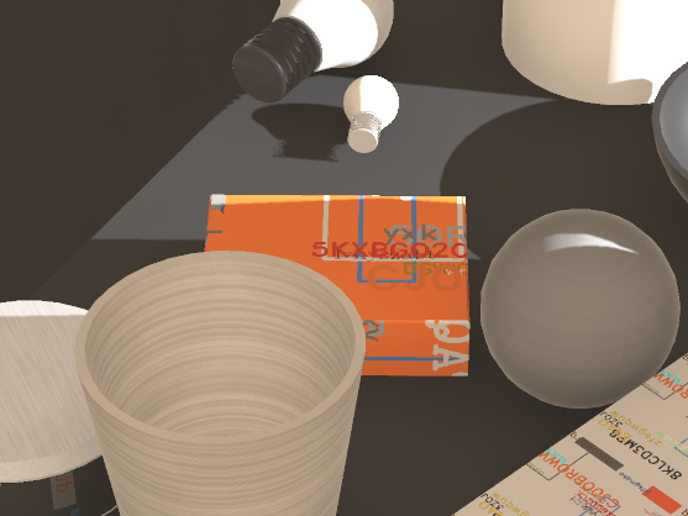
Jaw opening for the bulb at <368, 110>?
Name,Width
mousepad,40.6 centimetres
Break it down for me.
Distance from the camera: about 88.0 cm
Opposite edges: (346, 114), (395, 114)
Span in the image = 395 - 346 = 49 px
Focal length: about 2270 px
Real span = distance from the camera * span in the image / focal length = 88.0 * 49 / 2270 = 1.9 cm
